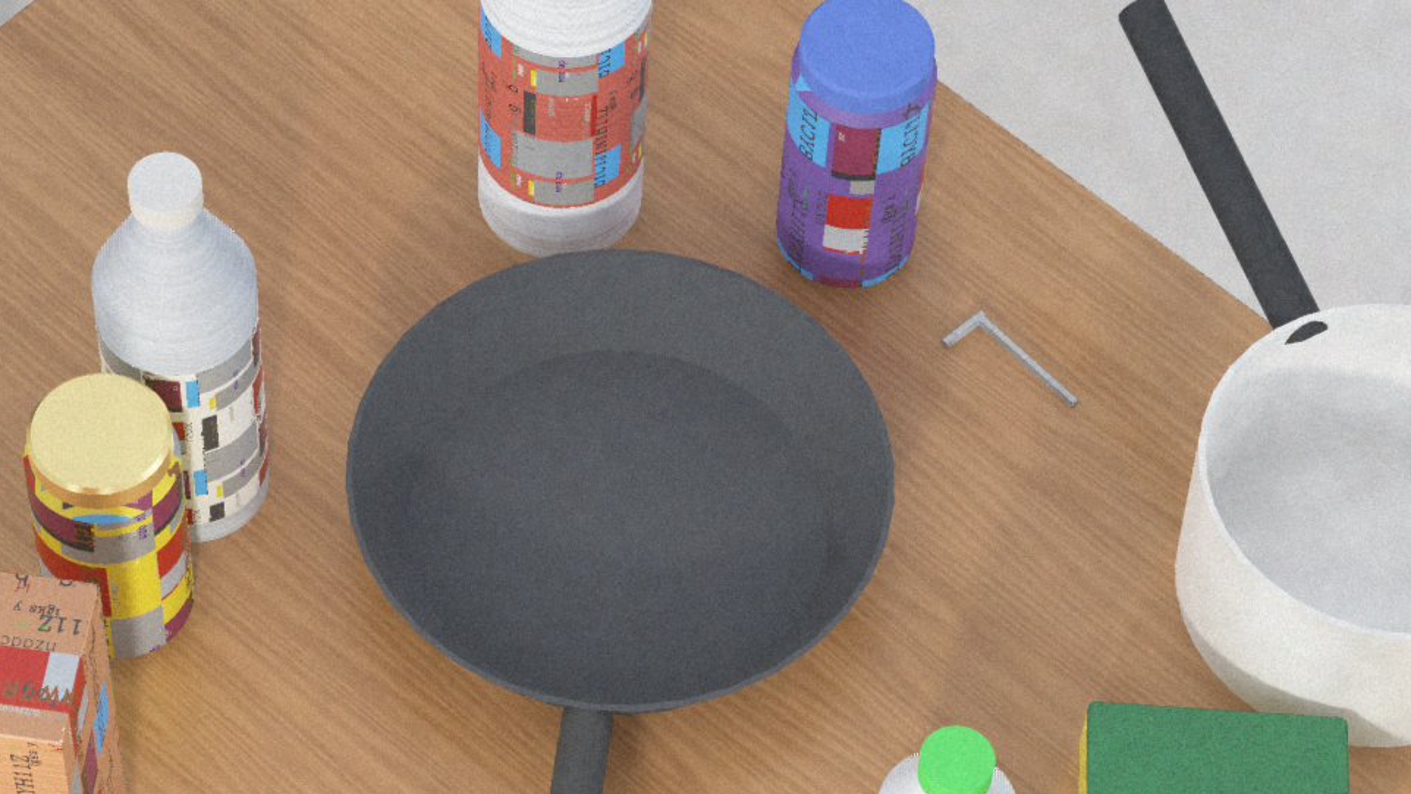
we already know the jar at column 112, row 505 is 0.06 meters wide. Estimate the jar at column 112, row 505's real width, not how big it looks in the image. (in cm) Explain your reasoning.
True span ≈ 6.0 cm (from the question)
Answer: 6.0 cm
